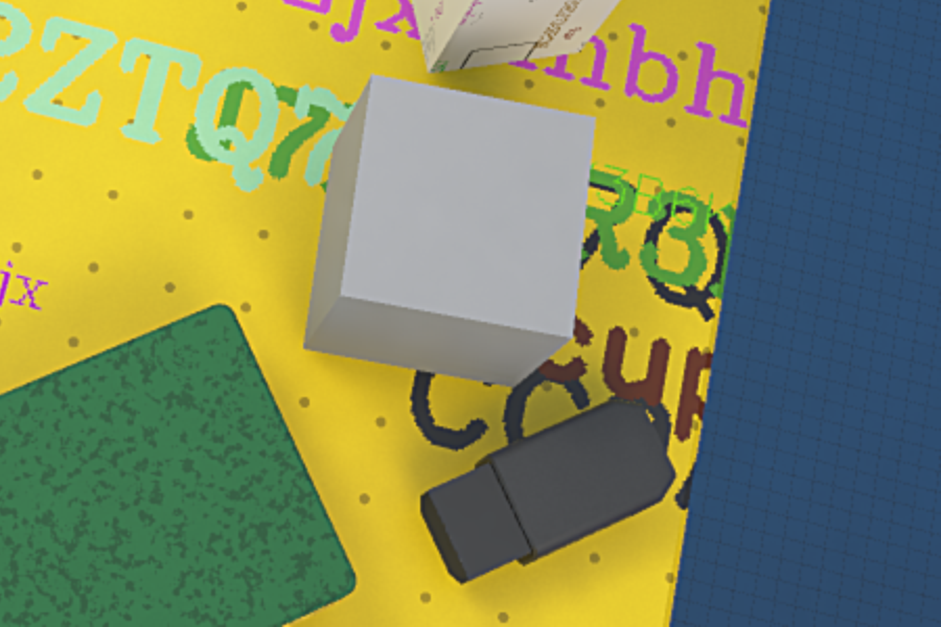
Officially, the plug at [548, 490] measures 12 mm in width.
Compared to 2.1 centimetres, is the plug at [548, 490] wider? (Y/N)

N.

